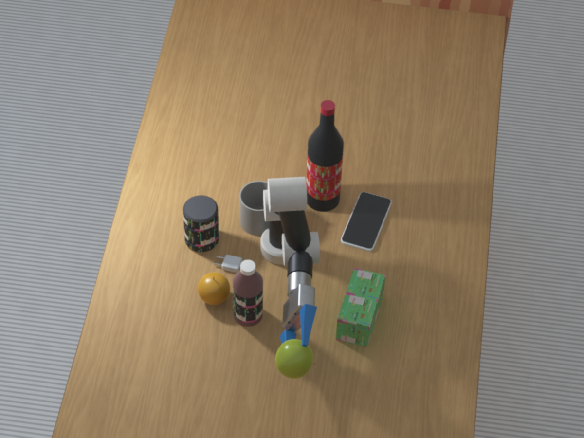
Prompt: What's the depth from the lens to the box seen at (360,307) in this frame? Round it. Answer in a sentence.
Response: The box seen at (360,307) sits about 304 centimeters away.

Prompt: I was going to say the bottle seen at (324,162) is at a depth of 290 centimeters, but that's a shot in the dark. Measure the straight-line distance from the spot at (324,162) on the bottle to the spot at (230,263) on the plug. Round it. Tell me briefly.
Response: roughly 29 centimeters

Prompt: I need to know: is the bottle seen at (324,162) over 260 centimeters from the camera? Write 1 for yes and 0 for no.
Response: 1

